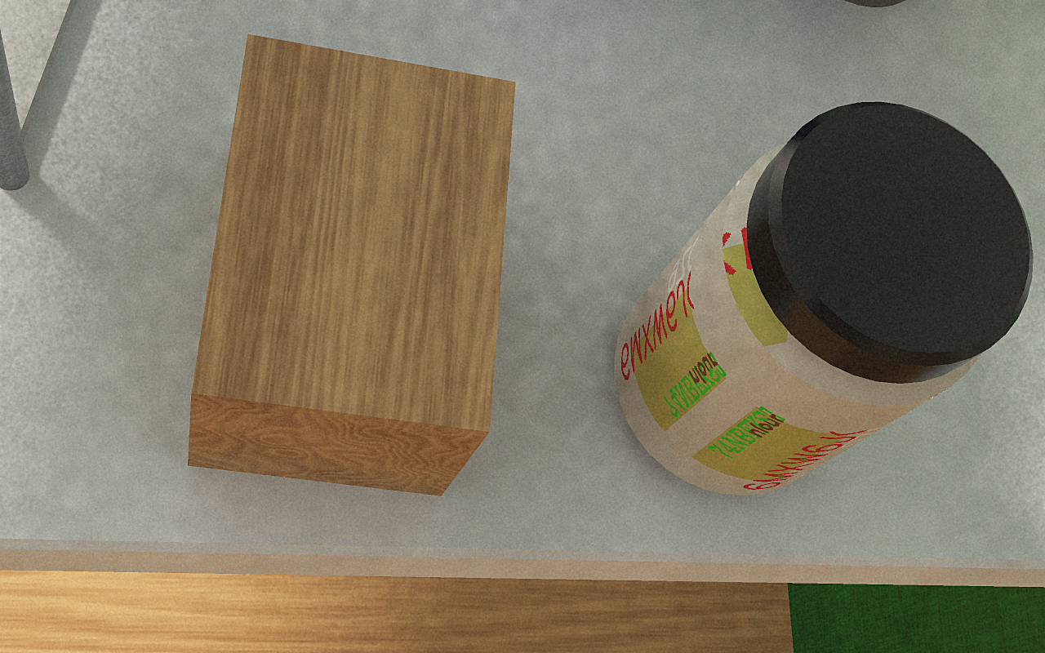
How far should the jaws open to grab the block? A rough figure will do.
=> 6cm
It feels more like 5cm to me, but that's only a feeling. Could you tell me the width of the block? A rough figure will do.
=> 6cm
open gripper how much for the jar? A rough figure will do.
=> 6cm
